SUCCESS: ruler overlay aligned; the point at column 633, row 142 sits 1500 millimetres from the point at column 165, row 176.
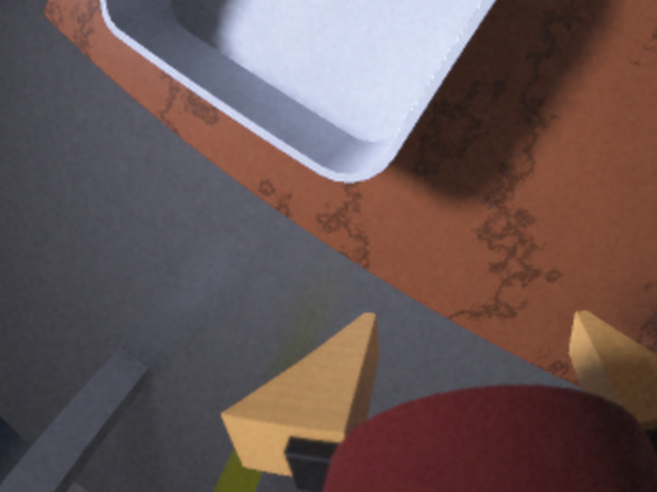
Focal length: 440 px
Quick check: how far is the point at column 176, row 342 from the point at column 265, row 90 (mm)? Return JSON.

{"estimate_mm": 1792}

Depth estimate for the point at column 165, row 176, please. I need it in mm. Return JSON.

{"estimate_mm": 1509}

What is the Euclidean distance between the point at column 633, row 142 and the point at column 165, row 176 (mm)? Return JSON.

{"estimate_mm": 1500}

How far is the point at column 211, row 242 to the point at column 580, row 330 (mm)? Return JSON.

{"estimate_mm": 1542}

